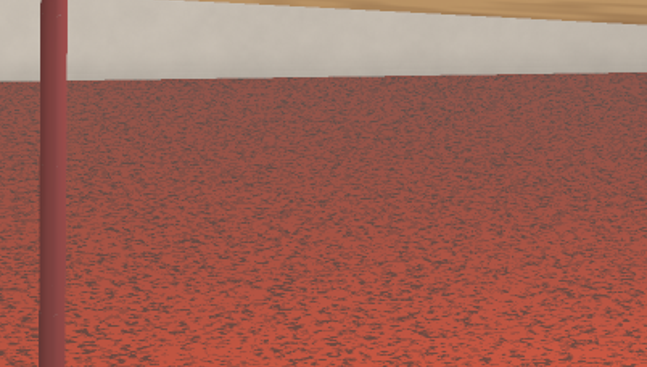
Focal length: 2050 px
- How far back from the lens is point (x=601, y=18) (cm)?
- approx. 43.4 centimetres
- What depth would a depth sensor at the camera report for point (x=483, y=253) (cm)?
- approx. 189.5 centimetres
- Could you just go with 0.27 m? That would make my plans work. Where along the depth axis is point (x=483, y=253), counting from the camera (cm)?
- approx. 189.5 centimetres
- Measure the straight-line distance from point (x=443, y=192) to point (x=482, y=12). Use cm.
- approx. 182.7 centimetres
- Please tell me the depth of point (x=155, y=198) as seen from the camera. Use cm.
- approx. 217.5 centimetres
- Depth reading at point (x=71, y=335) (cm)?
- approx. 151.4 centimetres
